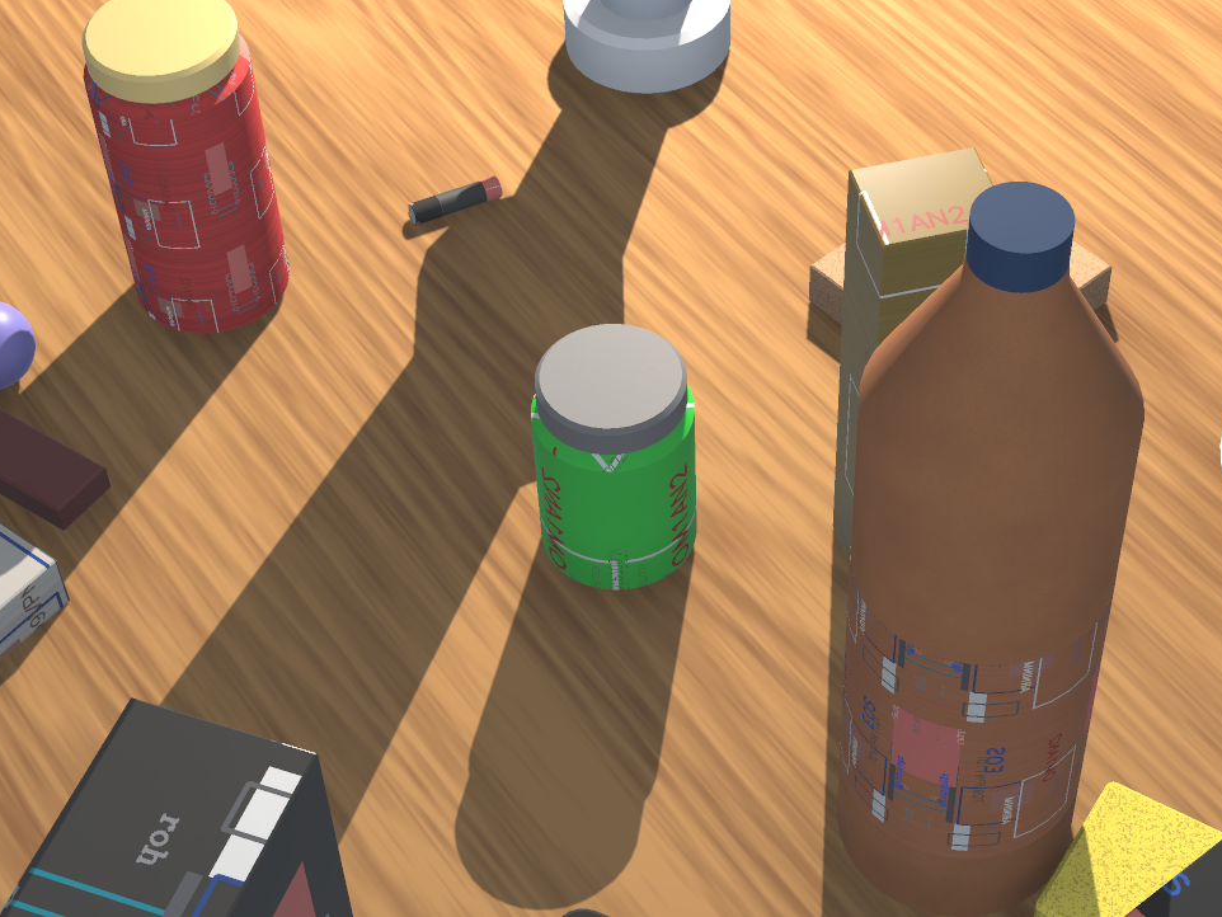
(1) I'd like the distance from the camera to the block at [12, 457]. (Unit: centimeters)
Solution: 106.4
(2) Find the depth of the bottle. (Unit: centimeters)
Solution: 76.7
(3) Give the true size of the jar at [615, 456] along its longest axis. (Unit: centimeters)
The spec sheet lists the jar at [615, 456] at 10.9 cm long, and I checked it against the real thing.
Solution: 10.9
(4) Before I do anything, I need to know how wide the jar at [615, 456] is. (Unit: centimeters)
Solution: 6.2
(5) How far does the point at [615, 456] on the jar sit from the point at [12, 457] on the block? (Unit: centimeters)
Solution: 27.6
